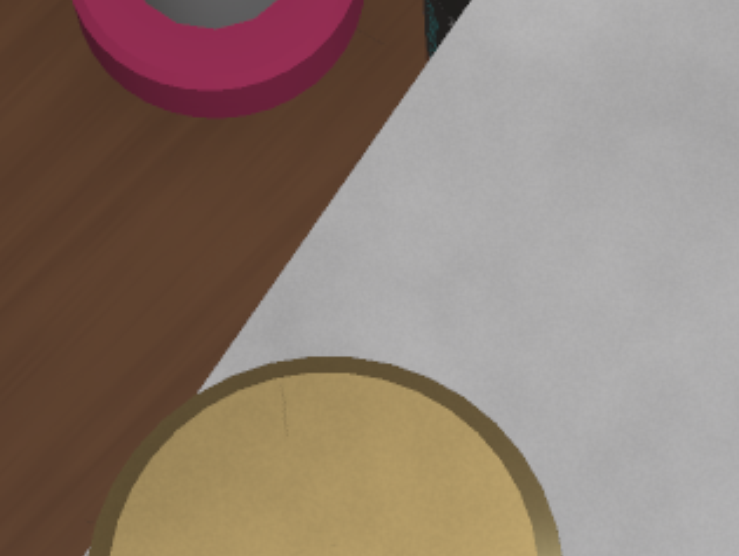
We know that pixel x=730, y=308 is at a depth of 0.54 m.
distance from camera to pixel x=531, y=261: 0.54 m
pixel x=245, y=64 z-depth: 1.04 m
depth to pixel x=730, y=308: 0.54 m
